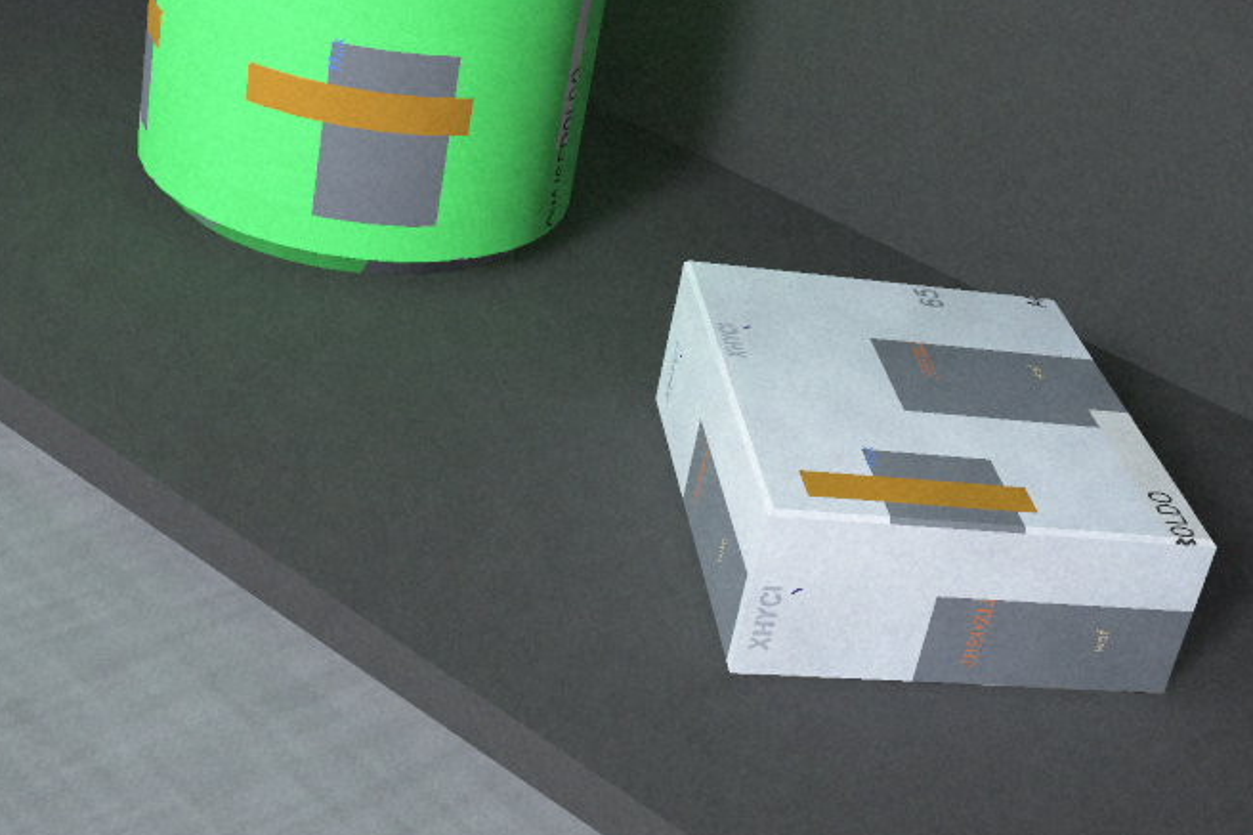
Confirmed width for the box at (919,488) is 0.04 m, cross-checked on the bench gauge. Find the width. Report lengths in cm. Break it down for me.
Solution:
Actual size = 4.0 cm (your figure)
There's nothing to calculate: the width is 4.0 cm.
